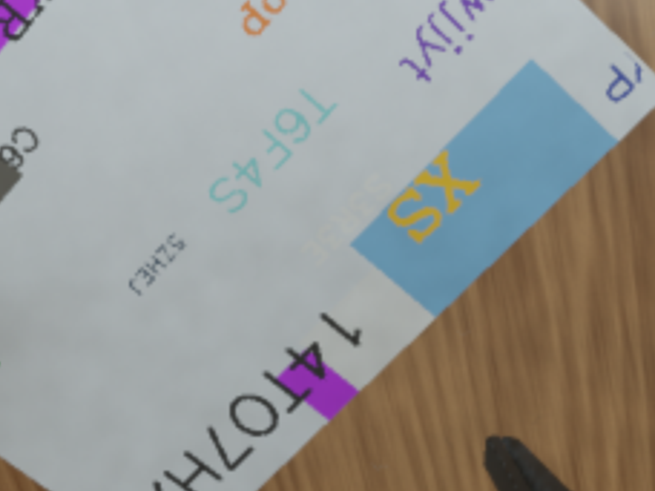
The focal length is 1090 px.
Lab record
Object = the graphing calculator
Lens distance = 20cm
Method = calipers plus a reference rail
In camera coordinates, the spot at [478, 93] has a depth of 25.1cm.
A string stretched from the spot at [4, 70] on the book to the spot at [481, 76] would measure 10.5cm.
